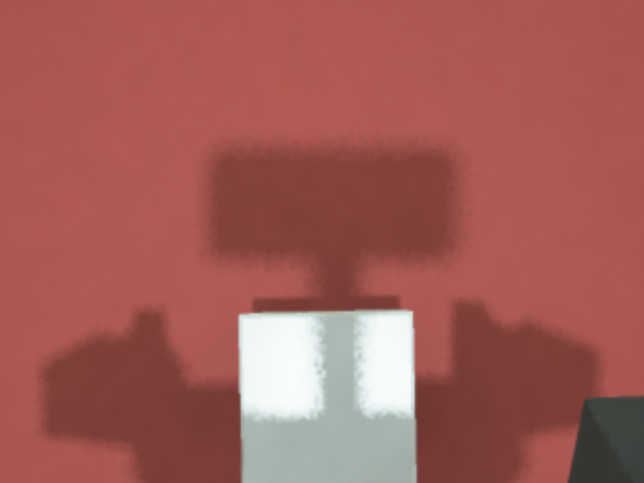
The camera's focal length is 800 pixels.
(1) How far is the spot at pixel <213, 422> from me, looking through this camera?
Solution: 249 millimetres
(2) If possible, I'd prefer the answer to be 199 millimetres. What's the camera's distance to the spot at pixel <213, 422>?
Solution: 249 millimetres
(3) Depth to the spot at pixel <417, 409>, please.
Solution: 248 millimetres
